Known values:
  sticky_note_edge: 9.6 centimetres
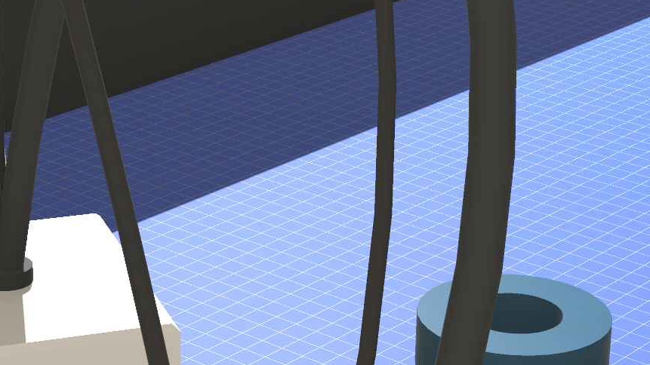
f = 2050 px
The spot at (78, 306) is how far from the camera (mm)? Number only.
592

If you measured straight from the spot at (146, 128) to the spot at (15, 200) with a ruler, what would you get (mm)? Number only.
310

